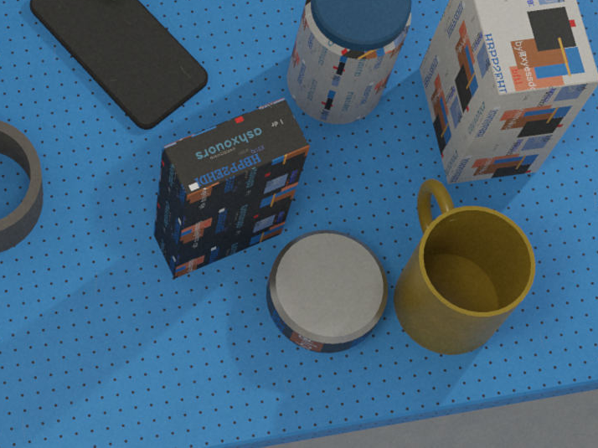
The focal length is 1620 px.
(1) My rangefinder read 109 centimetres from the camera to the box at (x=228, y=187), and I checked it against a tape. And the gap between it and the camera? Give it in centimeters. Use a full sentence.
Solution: Seen from the camera, the box at (x=228, y=187) lies at a depth of 109 centimetres.
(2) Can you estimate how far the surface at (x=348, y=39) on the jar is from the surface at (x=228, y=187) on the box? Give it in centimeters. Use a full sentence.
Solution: The segment joining the surface at (x=228, y=187) on the box and the surface at (x=348, y=39) on the jar has a length of 15.3 centimetres.
